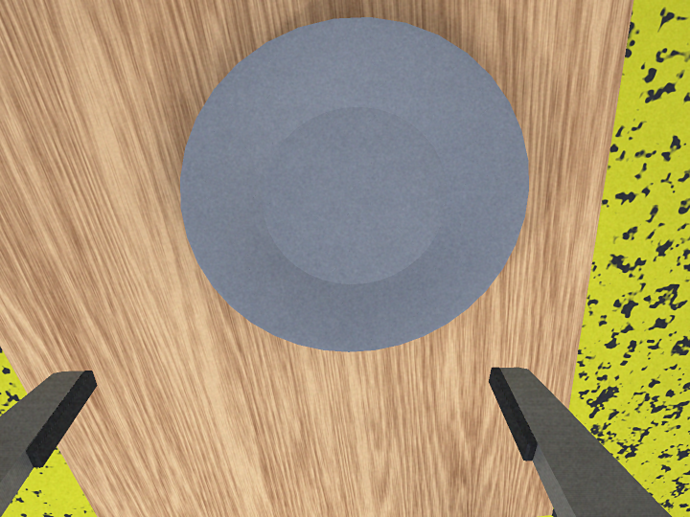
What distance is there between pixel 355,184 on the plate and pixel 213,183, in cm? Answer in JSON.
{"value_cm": 7.4}
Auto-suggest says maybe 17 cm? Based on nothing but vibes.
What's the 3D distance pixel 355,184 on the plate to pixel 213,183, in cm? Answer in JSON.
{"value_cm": 7.4}
